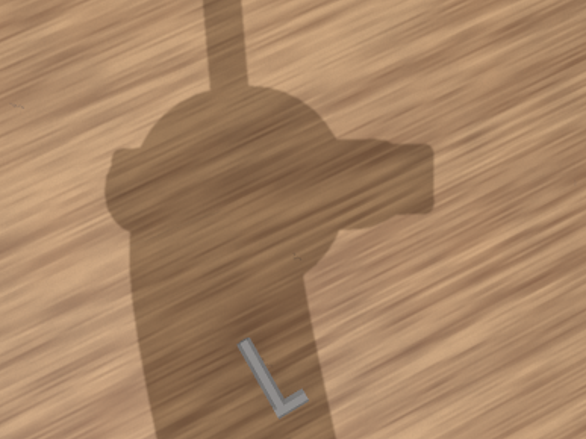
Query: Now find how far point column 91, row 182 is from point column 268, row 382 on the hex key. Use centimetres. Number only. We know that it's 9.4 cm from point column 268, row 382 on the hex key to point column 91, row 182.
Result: 9.4
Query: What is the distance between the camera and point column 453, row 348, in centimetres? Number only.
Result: 31.8
